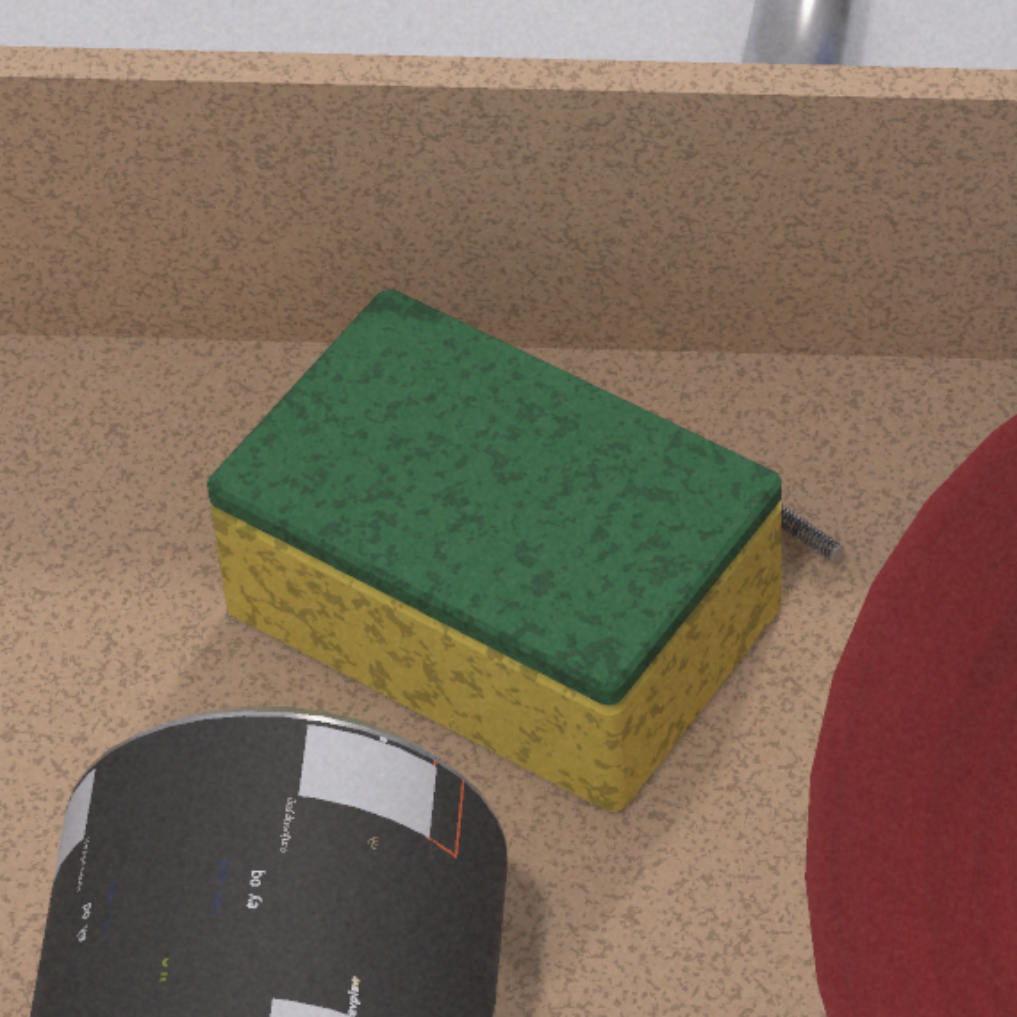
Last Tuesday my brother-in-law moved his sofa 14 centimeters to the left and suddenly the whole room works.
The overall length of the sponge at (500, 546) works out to 10 centimeters.
